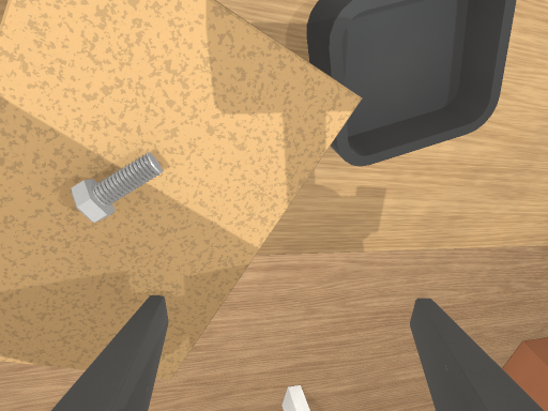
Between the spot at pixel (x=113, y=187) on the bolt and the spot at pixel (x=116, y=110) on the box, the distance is 2.3 centimetres.
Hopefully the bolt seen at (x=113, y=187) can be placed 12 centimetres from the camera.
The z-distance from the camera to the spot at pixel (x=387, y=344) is 159.5 centimetres.
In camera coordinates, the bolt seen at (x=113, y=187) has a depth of 12.2 centimetres.
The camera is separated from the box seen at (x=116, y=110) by 11.8 centimetres.
